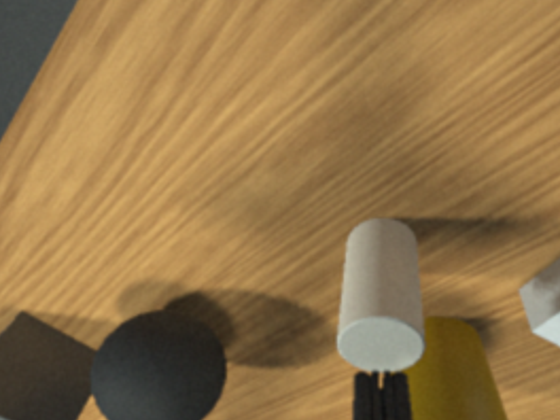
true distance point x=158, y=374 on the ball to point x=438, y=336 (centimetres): 11.6
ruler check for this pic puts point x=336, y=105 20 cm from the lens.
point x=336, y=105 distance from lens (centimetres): 20
